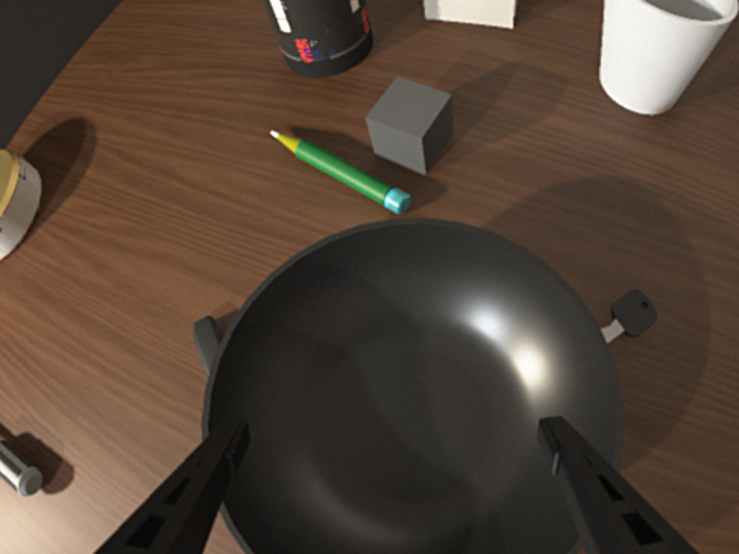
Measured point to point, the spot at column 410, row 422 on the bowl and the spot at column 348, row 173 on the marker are 13.1 cm apart.
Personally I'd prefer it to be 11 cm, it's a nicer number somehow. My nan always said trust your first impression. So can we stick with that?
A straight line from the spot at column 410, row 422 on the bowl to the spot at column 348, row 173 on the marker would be 13.1 cm long.
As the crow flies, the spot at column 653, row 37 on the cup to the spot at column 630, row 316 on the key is 14 cm.
